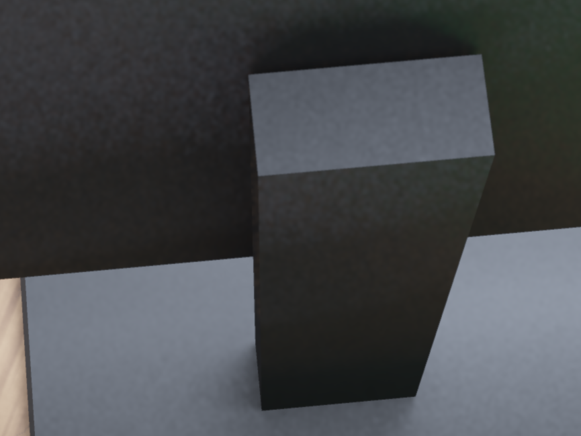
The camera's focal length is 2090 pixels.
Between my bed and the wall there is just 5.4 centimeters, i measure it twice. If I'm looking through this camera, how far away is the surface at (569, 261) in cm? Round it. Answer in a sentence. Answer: Measured from the camera, the surface at (569, 261) is 76 centimeters away.
